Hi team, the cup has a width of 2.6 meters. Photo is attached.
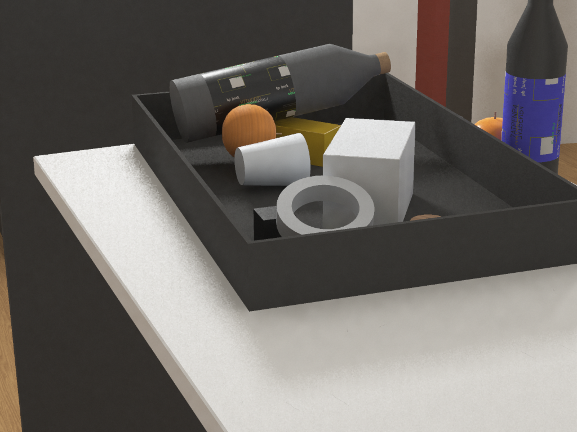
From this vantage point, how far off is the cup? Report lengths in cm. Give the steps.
2.6 meters can't be right, so I'll go by the picture.
Real size ≈ 5.9 cm
Opposite edges: (267, 141), (277, 185)
Size in pixels = sqrt((277 - 267)^2 + (185 - 141)^2) = 45 px
Focal length ≈ 1180 px
Distance = focal length * real size / size in pixels = 1180 * 5.9 / 45 = 154.7 cm
